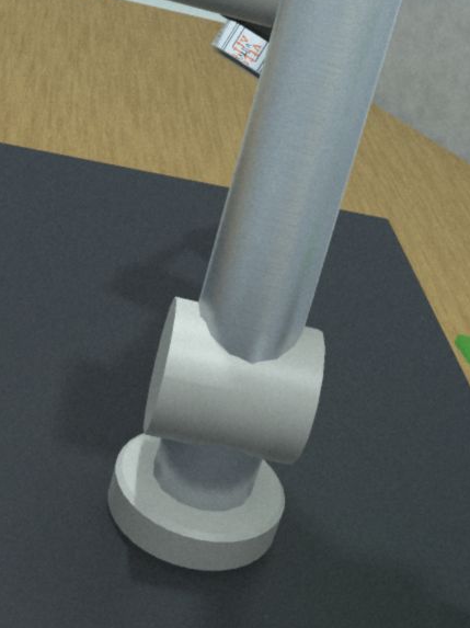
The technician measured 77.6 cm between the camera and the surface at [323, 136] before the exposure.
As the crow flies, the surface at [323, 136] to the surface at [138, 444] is 30.1 cm.
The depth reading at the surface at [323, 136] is 77.6 cm.
